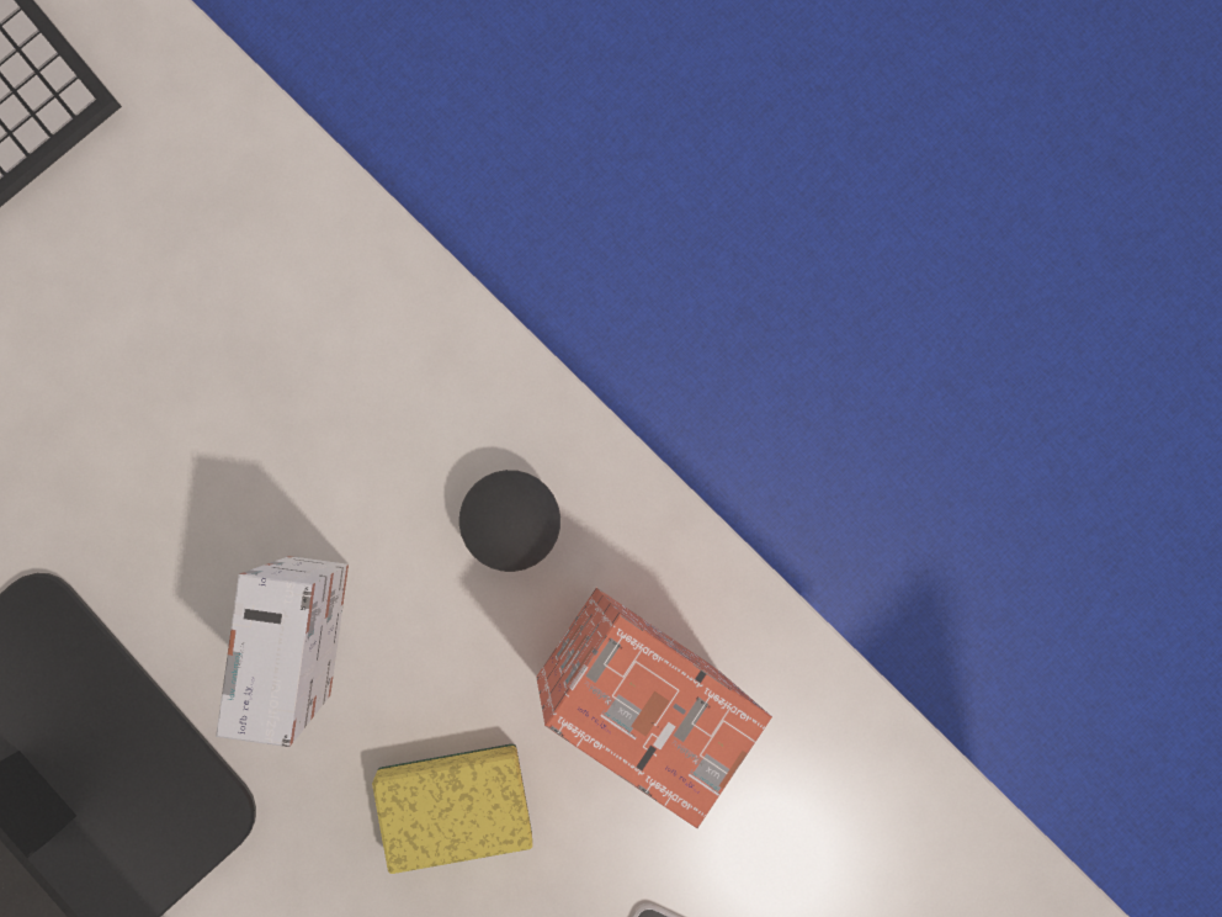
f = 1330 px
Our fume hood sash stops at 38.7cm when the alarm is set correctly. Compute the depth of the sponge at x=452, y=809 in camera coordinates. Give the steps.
Physical span ≈ 6.3 cm
Endpoints: (442, 756), (461, 860)
Span in pixels = √((461 − 442)² + (860 − 756)²) = 106 px
Depth = focal length × physical span / span in pixels = 1330 × 6.3 / 106 = 79.0 cm
